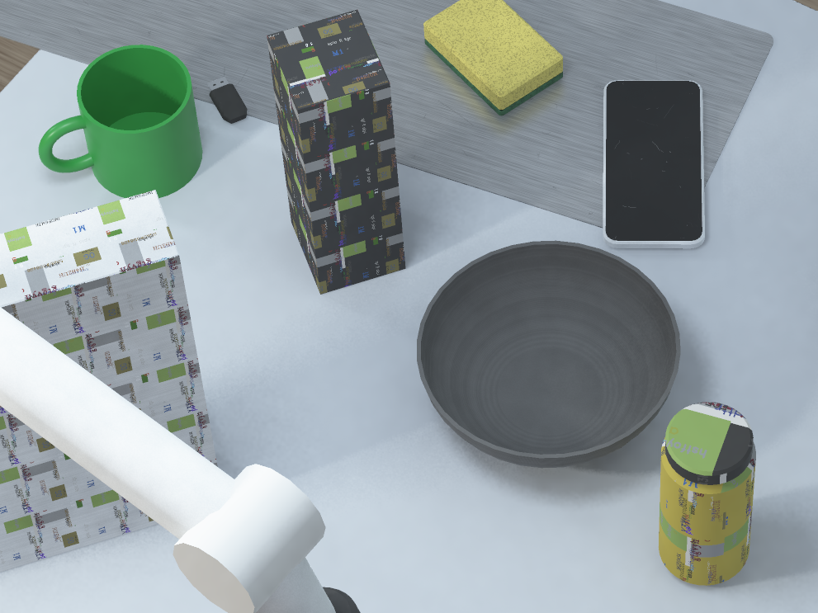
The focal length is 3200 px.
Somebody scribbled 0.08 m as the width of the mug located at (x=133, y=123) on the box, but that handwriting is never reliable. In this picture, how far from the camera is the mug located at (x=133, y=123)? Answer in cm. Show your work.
Physical span ≈ 9.7 cm
Edges: (77, 98), (201, 145)
Span in the image = √((201 - 77)² + (145 - 98)²) = 133 px
Depth = focal length · physical span / span in the image = 3200 · 9.7 / 133 = 233.4 cm
